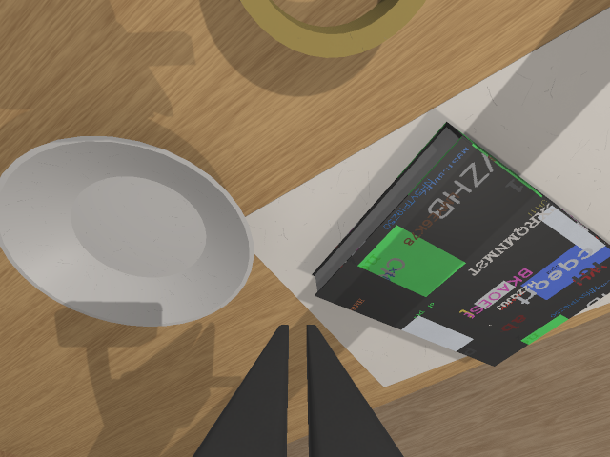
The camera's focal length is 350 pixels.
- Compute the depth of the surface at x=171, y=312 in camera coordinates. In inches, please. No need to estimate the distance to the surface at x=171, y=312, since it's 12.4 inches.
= 12.4
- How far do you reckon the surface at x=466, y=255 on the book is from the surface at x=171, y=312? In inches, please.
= 10.2
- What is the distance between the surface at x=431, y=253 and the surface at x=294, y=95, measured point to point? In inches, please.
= 6.5
